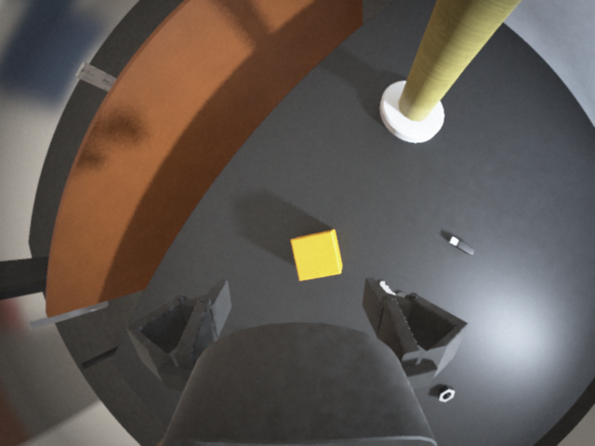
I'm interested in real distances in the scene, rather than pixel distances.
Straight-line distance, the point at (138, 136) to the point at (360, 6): 0.749 m.
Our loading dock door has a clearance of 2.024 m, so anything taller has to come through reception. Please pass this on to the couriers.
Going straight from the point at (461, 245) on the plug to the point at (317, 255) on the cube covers 0.192 m.
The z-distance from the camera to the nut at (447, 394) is 0.252 m.
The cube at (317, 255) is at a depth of 0.255 m.
